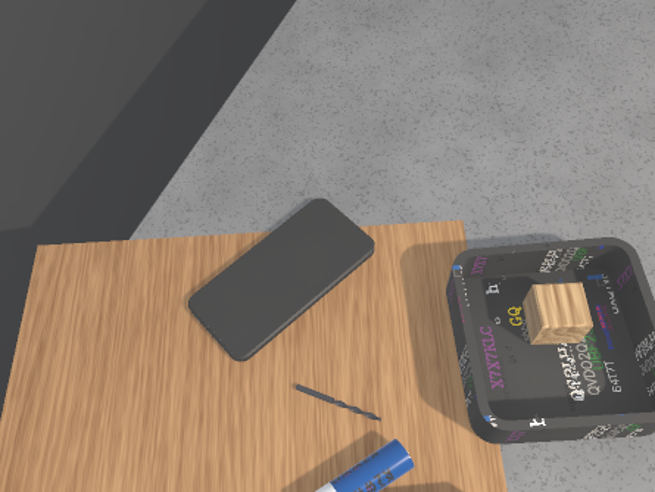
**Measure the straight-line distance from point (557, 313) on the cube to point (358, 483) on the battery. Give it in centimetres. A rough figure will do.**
about 17 centimeters

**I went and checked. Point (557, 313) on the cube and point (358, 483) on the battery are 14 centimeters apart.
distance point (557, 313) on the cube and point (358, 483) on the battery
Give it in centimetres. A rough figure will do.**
14 centimeters

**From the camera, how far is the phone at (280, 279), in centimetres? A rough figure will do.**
about 39 centimeters

